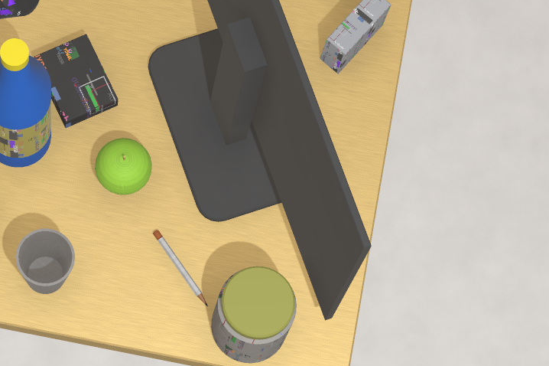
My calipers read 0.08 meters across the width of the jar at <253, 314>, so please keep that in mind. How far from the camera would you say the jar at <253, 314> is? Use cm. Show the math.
Physical span = 8.0 cm (from the question)
Opposite edges: (216, 302), (289, 326)
Span in the image = √((289 − 216)² + (326 − 302)²) = 77 px
Focal length ≈ 2340 px
Distance from the camera = focal length × physical span / span in the image = 2340 × 8.0 / 77 = 243.1 cm
